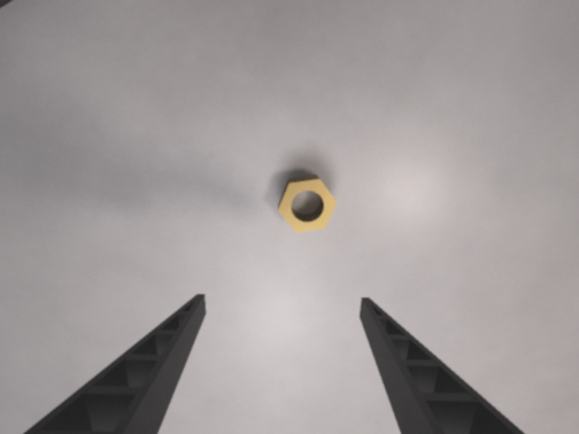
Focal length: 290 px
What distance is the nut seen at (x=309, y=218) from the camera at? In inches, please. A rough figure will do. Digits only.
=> 7
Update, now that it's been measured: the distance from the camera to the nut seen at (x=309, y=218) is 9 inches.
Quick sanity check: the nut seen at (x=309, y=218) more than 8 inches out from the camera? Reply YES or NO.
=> YES
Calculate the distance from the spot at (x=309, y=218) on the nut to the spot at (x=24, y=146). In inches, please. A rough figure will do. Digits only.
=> 9
